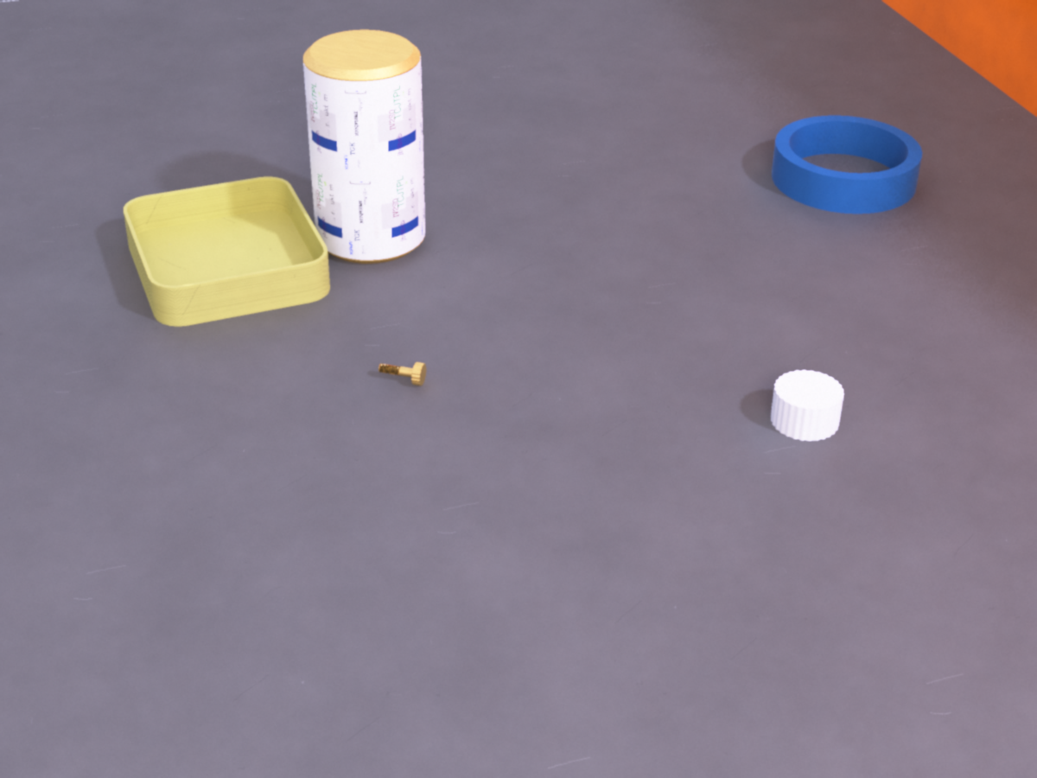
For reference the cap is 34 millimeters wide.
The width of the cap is 34 millimeters.
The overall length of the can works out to 135 millimeters.
